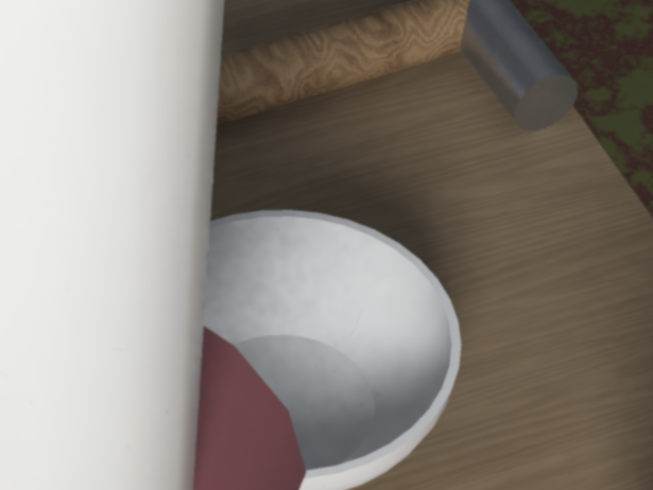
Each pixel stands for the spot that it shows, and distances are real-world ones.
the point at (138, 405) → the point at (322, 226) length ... 31 centimetres
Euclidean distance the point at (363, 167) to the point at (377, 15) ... 6 centimetres
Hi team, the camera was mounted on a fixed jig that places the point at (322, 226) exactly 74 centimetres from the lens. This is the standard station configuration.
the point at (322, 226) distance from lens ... 74 centimetres
